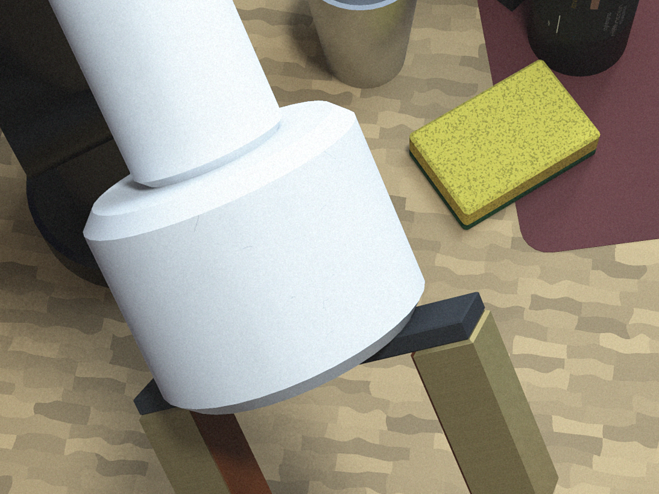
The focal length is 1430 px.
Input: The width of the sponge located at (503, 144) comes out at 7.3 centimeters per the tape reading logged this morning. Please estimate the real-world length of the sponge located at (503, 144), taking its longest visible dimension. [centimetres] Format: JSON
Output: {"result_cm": 11}
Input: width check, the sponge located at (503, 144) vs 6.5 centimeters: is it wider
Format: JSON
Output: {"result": true}
